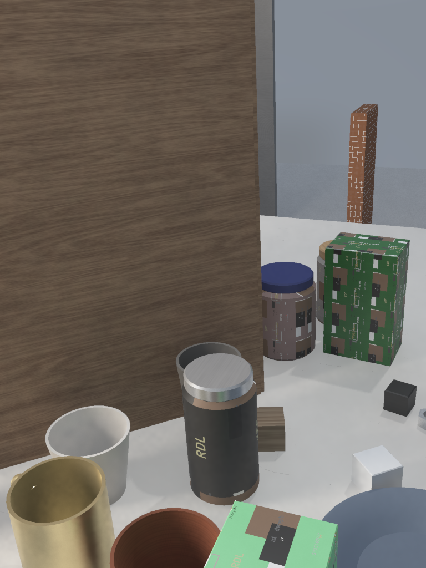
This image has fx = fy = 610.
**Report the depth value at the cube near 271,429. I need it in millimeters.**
670 millimeters

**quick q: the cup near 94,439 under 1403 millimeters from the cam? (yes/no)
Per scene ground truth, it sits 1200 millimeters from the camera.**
yes

